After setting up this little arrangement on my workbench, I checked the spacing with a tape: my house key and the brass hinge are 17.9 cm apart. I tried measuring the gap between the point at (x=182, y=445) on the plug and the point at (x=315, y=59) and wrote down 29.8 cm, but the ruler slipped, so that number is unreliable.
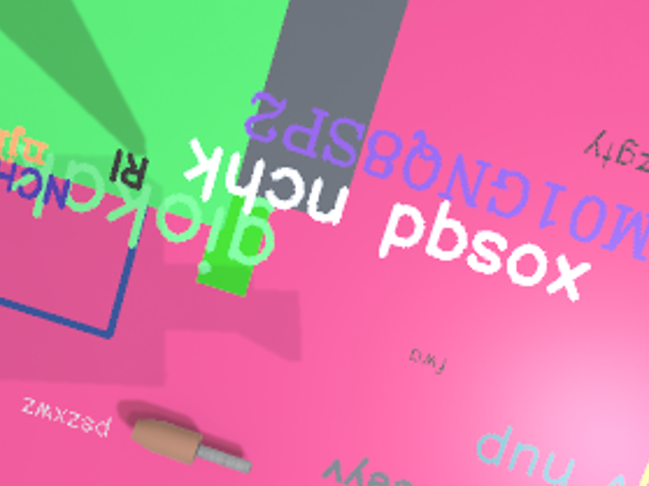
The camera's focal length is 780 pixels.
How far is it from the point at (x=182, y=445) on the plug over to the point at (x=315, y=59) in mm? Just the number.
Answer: 122
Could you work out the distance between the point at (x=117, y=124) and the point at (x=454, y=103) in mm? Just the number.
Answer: 101
